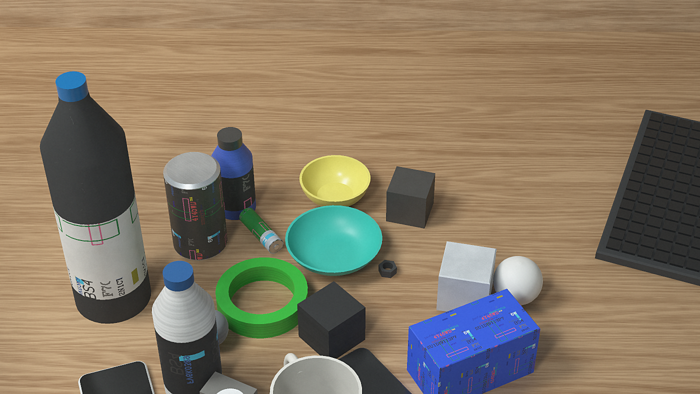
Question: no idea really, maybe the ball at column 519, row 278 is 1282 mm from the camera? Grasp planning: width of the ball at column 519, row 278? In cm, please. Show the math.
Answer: Depth ≈ 134.4 cm
Endpoints: (497, 267), (541, 289)
Size in pixels = √((541 − 497)² + (289 − 267)²) = 49 px
Focal length ≈ 1180 px
Real size = depth × size in pixels / focal length = 134.4 × 49 / 1180 = 5.6 cm
